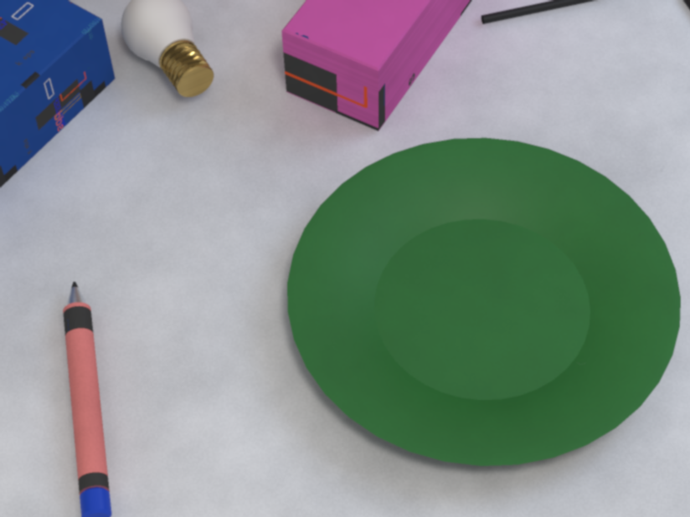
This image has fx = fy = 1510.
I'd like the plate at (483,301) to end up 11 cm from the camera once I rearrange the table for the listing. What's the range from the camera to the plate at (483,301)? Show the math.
Actual span ≈ 14.3 cm
Endpoints: (287, 302), (680, 302)
Span in the image = 680 − 287 = 393 px
Depth = focal length × actual span ÷ span in the image = 1510 × 14.3 ÷ 393 = 54.9 cm
